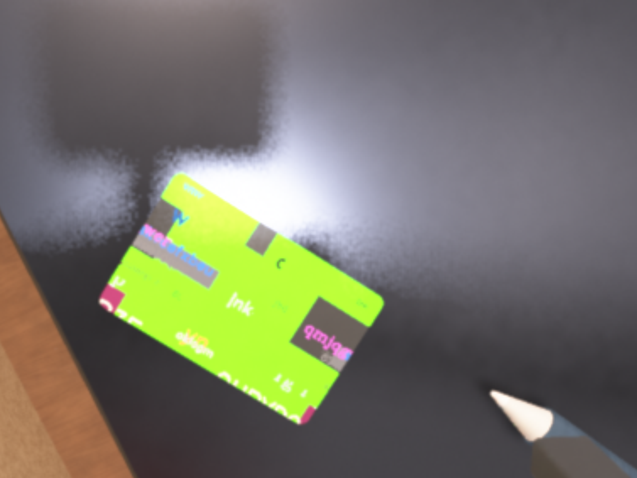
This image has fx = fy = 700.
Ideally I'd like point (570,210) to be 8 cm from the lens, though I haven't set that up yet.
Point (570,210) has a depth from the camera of 25.9 cm.
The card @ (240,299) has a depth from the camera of 24.1 cm.
